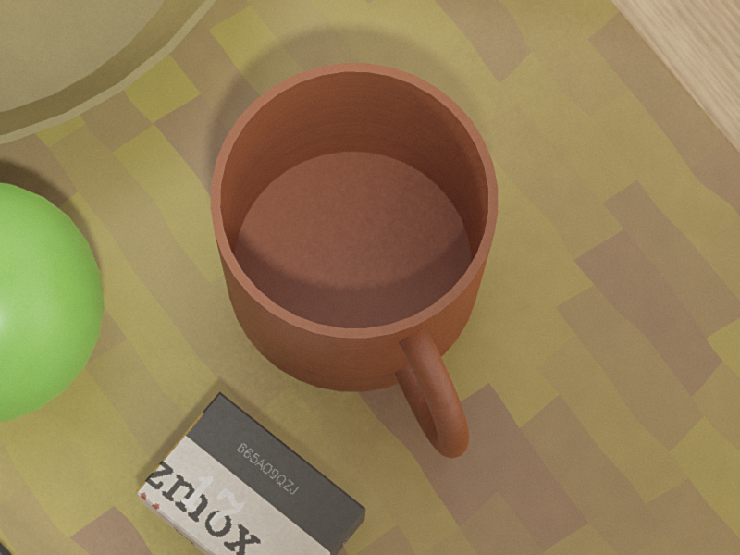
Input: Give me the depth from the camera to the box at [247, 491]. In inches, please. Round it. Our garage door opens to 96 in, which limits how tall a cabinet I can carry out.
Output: I'd estimate 24 in.
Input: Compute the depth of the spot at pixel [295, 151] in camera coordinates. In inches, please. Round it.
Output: Looks like 26 in.
